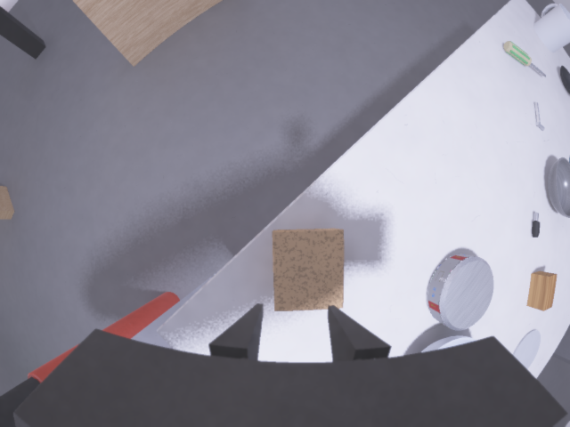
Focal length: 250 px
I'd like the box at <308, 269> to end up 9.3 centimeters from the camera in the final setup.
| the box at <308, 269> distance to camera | 20.4 centimeters |
